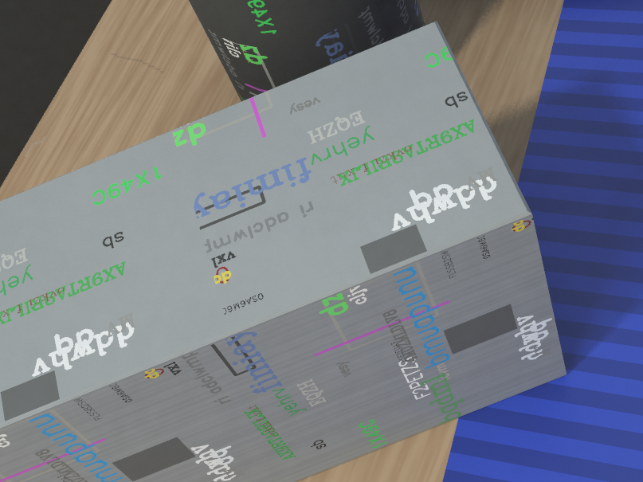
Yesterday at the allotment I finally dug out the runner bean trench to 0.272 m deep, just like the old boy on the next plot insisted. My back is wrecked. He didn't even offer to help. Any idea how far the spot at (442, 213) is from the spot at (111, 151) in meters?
0.193 m
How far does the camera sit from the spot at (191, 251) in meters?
0.29 m
